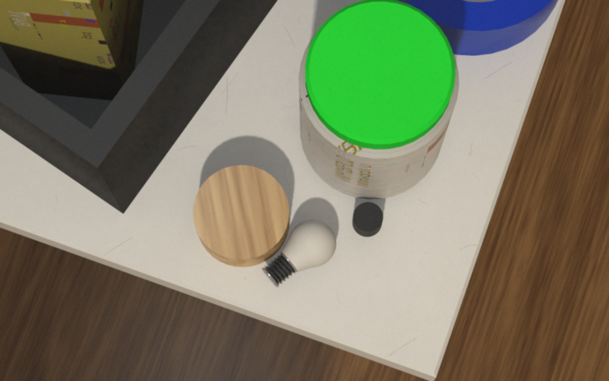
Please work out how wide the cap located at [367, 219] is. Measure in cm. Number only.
1.6
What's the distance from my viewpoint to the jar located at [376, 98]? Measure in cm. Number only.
84.1
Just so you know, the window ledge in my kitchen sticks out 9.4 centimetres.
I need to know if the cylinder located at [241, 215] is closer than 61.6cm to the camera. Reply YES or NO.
NO.
